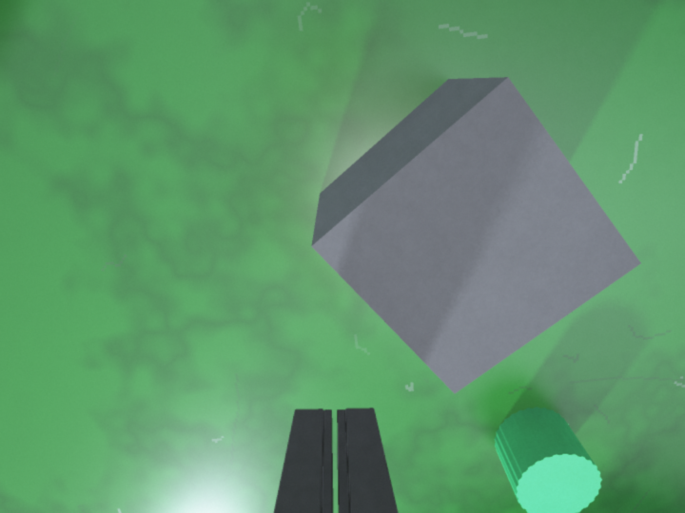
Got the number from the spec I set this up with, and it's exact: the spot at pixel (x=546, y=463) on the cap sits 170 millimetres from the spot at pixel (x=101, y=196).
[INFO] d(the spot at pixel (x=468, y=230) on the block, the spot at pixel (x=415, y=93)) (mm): 58
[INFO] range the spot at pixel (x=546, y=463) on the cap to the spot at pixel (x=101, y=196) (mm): 170
